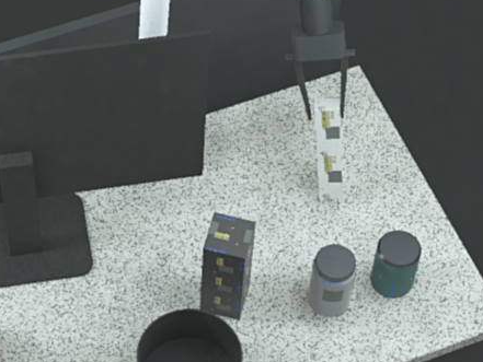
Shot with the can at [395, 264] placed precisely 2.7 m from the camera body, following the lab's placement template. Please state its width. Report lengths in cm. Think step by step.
Depth ≈ 270.0 cm, as given
Endpoints: (374, 258), (416, 269)
Size in the image = sqrt((416 - 374)^2 + (269 - 258)^2) = 43 px
Focal length ≈ 1640 px
Real size = depth * size in the image / focal length = 270.0 * 43 / 1640 = 7.1 cm
